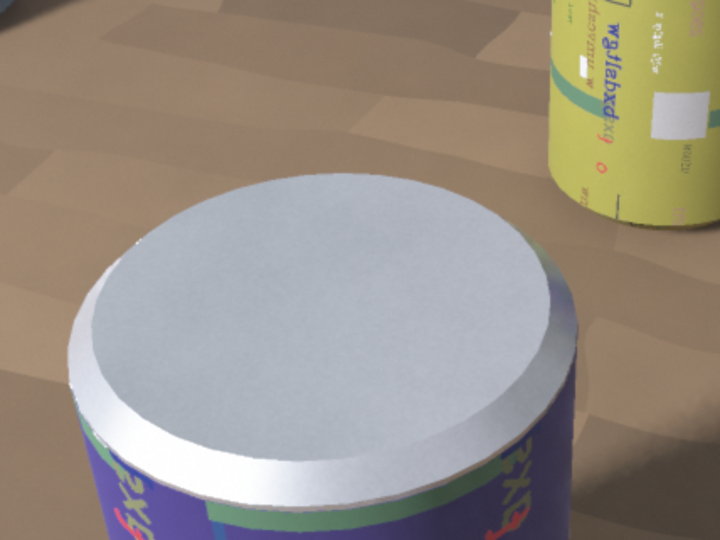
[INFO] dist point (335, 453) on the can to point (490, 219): 5.5 cm.
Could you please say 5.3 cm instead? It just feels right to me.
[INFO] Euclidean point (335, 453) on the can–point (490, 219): 5.5 cm.
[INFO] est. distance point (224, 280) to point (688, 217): 21 cm.
